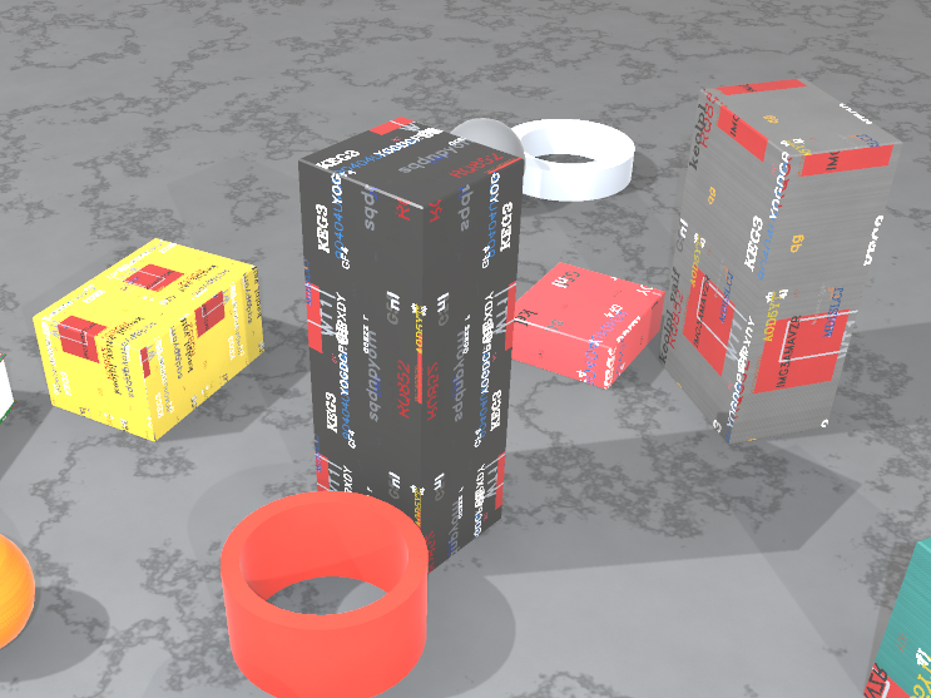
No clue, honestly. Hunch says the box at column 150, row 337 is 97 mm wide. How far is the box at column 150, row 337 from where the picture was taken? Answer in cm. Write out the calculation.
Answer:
Physical size ≈ 9.8 cm
Opposite edges: (110, 268), (198, 405)
Size in pixels = sqrt((198 - 110)^2 + (405 - 268)^2) = 163 px
Focal length ≈ 1190 px
Depth = focal length * physical size / size in pixels = 1190 * 9.8 / 163 = 71.5 cm
